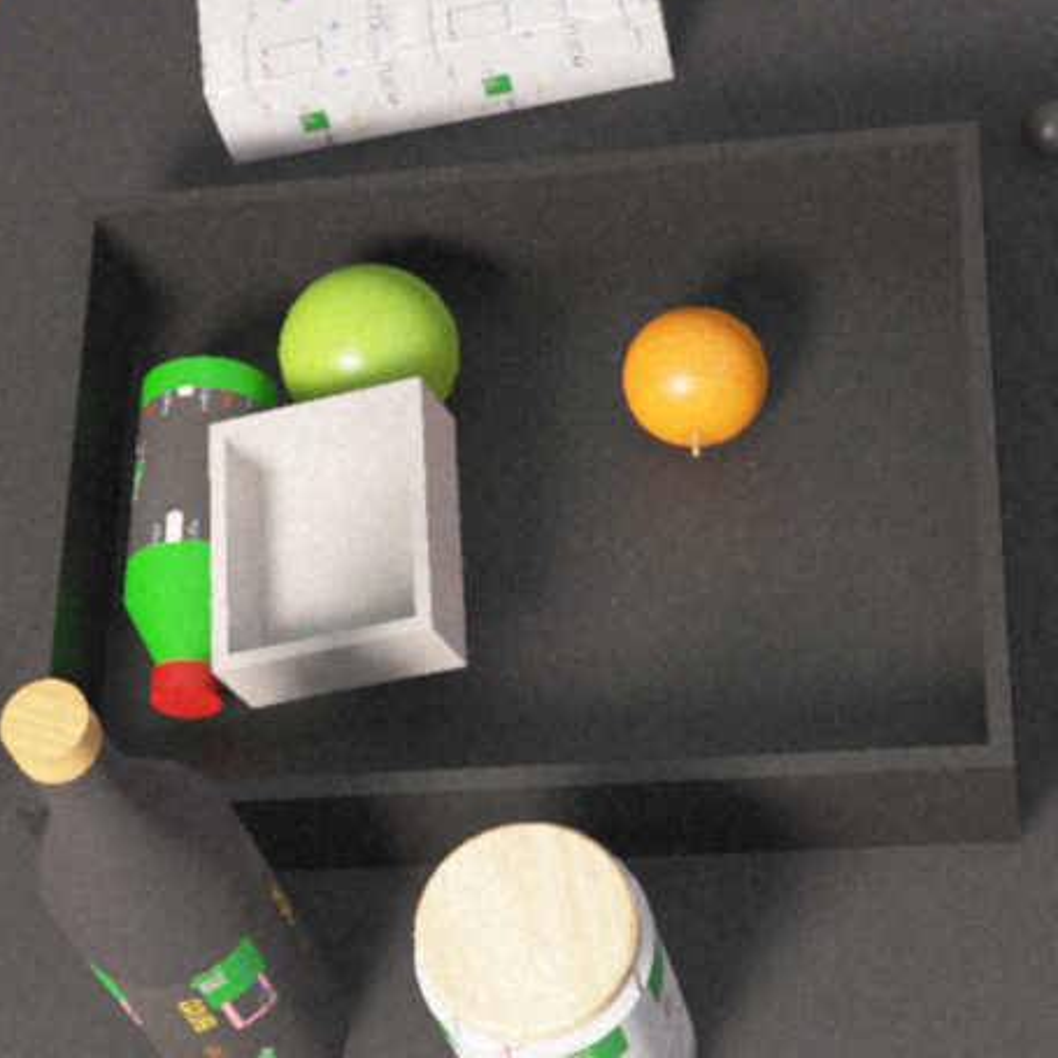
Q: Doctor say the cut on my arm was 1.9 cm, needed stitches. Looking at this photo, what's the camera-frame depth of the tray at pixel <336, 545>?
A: Maybe 136.9 cm.
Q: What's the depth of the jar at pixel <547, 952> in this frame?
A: Looks like 116.5 cm.
